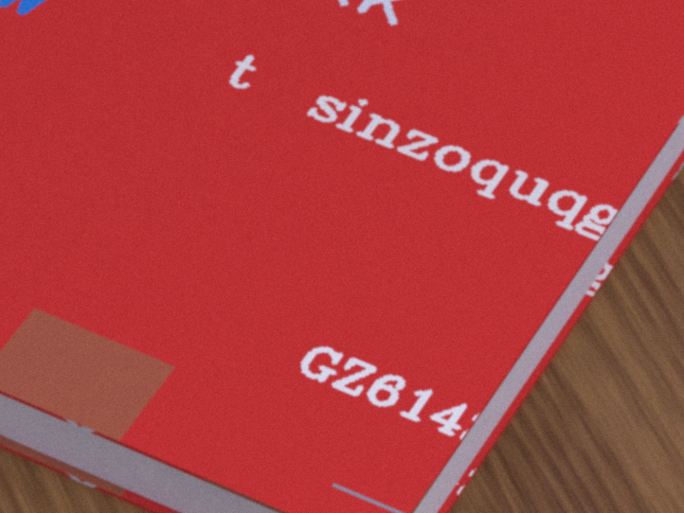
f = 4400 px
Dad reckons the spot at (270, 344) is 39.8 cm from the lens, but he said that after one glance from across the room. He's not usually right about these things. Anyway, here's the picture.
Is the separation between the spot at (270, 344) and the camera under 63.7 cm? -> No.
